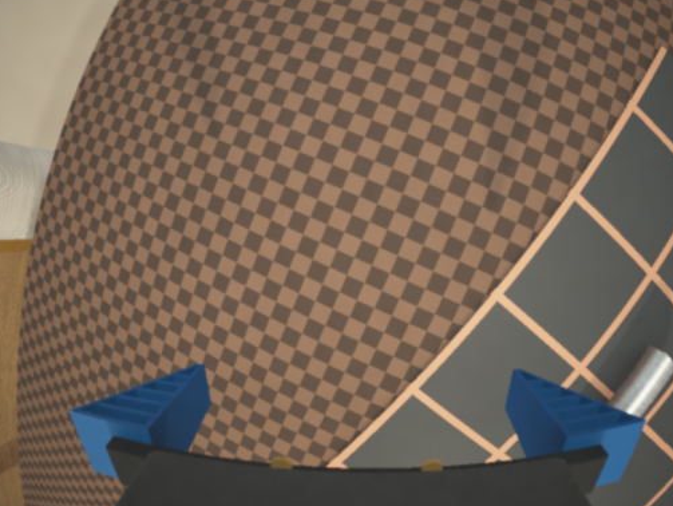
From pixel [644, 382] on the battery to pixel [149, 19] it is 32.7cm.
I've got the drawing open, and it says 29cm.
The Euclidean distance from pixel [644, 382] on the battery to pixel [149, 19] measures 29cm.
